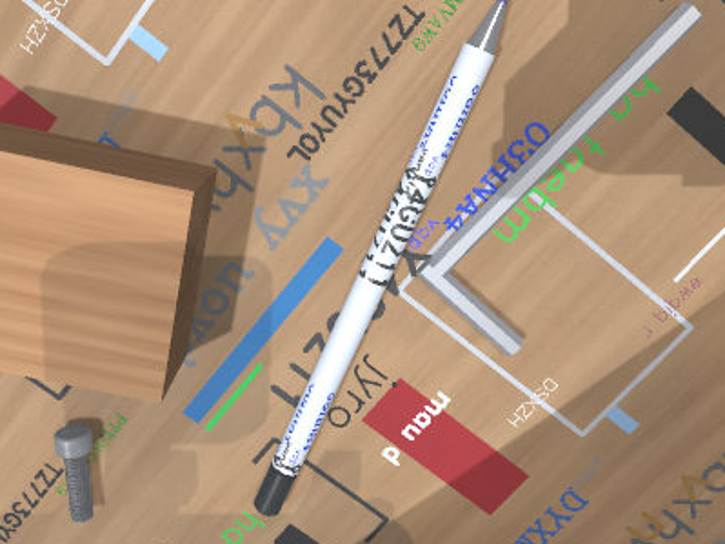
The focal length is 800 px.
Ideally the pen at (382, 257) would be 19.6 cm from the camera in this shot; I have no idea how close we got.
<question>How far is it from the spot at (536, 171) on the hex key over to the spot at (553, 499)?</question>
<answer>About 9.1 cm, straight-line.</answer>
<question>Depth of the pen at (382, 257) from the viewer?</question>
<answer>Roughly 19 cm.</answer>
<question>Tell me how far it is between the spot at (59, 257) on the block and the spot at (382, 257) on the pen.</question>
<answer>7.2 cm</answer>
